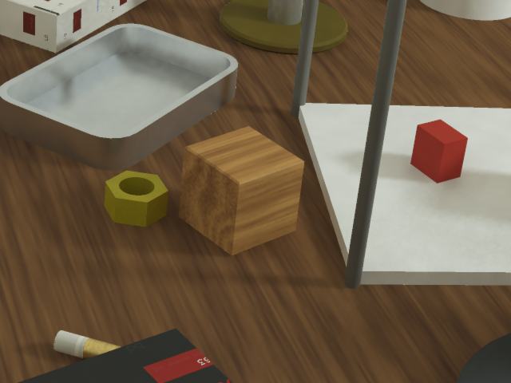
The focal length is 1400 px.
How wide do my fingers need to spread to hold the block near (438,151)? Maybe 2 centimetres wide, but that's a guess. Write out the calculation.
Distance ≈ 86.9 cm
Opposite edges: (413, 146), (463, 156)
Span in the image = √((463 - 413)² + (156 - 146)²) = 51 px
Physical span = distance × span in the image / focal length = 86.9 × 51 / 1400 = 3.2 cm
